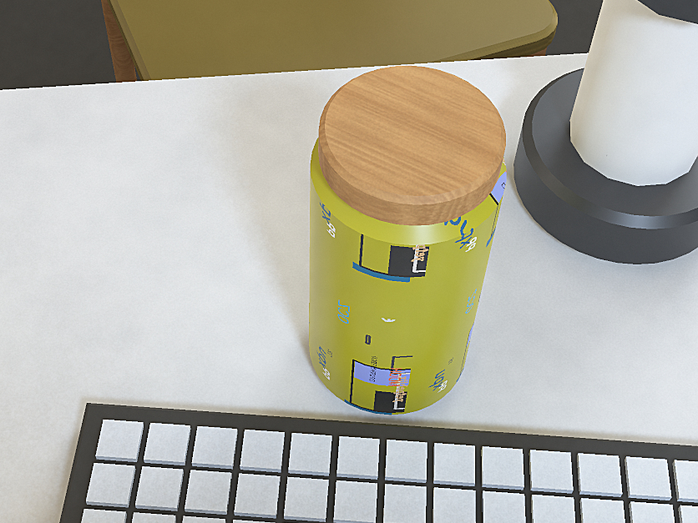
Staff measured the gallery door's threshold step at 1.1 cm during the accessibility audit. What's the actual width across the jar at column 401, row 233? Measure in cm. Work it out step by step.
Depth ≈ 39.6 cm
Edges: (310, 239), (492, 240)
Size in pixels = √((492 − 310)² + (240 − 239)²) = 182 px
Focal length ≈ 1110 px
Real size = depth × size in pixels / focal length = 39.6 × 182 / 1110 = 6.5 cm
